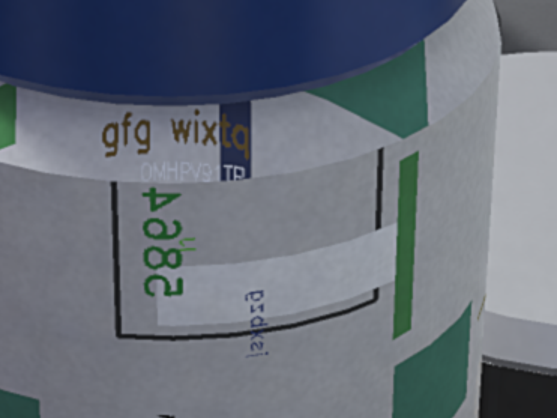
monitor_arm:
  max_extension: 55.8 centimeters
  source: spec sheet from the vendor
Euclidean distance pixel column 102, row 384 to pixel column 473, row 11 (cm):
5
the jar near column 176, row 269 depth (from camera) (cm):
22.2
